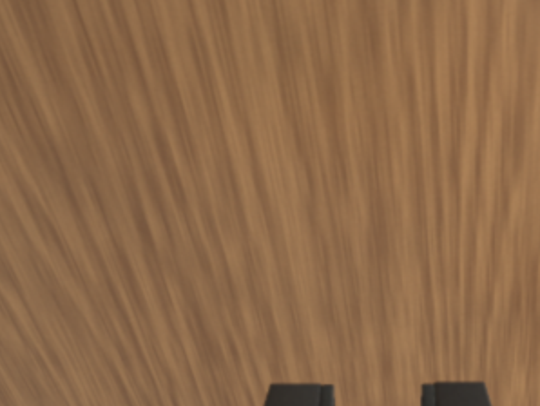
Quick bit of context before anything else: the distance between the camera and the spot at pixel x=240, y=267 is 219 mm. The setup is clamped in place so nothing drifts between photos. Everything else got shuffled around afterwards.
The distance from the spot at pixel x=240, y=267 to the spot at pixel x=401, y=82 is 82 mm.
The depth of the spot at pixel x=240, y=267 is 219 mm.
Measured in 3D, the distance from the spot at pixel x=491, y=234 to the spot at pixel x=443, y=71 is 58 mm.
